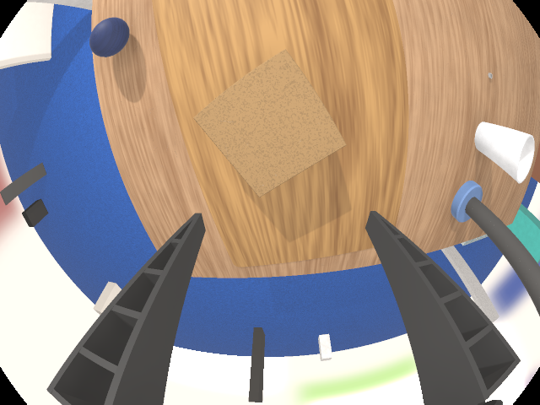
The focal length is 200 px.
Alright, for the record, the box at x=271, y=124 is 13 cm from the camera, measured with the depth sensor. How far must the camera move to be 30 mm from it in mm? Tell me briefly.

That would be 100 mm.

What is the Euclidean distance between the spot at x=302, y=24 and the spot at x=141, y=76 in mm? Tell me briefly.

Straight line: 165 mm.

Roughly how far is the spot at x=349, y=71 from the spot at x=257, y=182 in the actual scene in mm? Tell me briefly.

Straight line: 134 mm.

